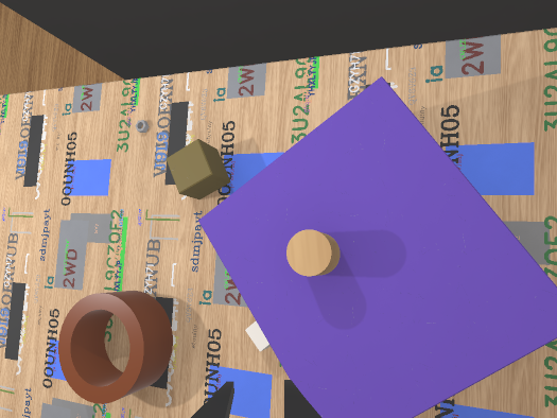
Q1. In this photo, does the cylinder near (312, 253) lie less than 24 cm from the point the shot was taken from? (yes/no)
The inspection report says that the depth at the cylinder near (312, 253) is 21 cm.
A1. yes

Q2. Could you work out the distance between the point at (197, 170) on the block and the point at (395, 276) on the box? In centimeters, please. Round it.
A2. 17

